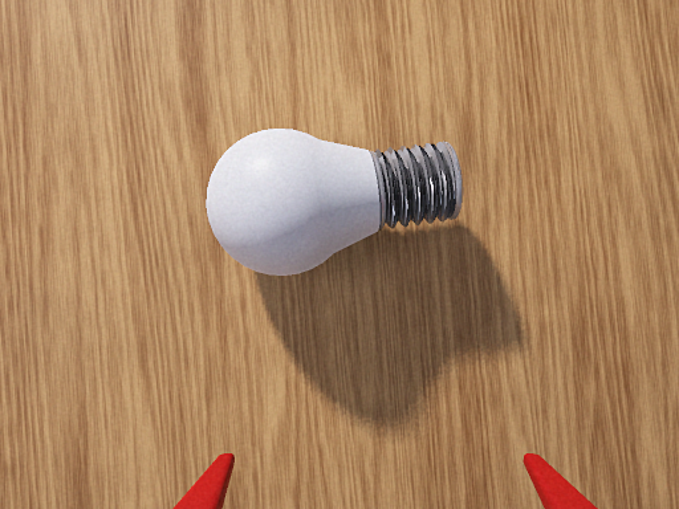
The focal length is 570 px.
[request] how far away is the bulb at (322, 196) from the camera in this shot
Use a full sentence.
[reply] Along the camera's viewing axis, the bulb at (322, 196) is 160 mm out.
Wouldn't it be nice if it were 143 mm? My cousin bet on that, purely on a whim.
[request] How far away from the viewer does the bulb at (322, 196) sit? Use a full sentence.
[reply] The distance between the lens and the bulb at (322, 196) is 160 mm.
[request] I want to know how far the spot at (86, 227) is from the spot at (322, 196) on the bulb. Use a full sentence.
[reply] The direct distance between the spot at (322, 196) on the bulb and the spot at (86, 227) works out to 88 mm.
